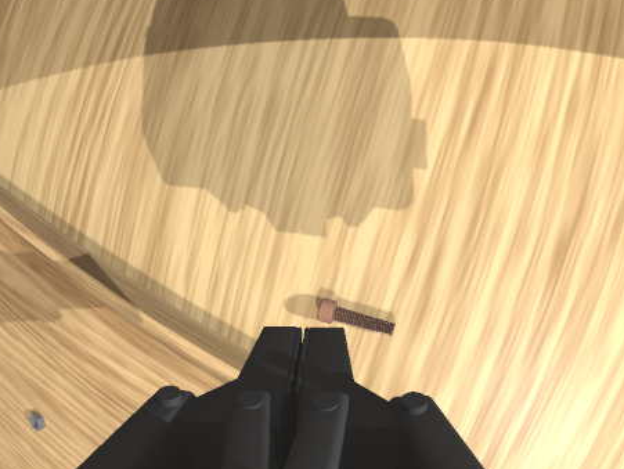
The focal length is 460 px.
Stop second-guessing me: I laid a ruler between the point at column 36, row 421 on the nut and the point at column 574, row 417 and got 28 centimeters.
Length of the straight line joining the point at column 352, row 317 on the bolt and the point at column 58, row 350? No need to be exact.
Straight line: 16 centimeters.
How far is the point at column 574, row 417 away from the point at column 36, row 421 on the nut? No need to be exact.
I get 28 centimeters.
